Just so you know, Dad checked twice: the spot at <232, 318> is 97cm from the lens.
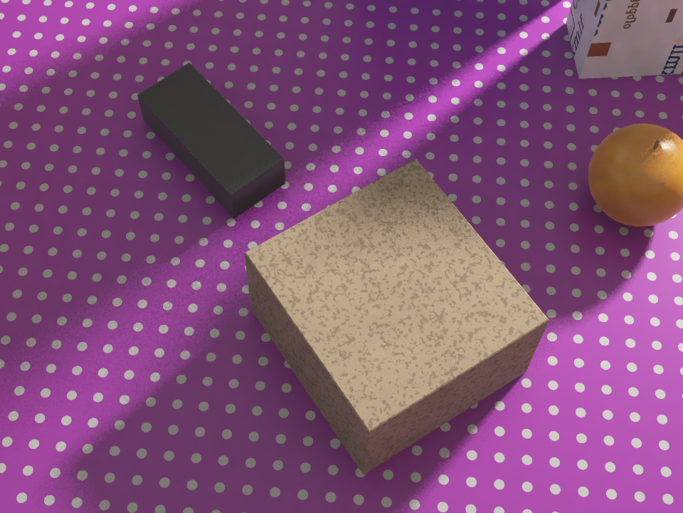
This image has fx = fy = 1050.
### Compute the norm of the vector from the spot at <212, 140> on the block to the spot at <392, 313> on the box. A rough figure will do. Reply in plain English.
The segment joining the spot at <212, 140> on the block and the spot at <392, 313> on the box has a length of 28cm.

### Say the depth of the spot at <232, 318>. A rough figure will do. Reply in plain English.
The camera sees the spot at <232, 318> at a depth of 97cm.

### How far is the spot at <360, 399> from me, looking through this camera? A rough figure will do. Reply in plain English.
The depth of the spot at <360, 399> is 82cm.

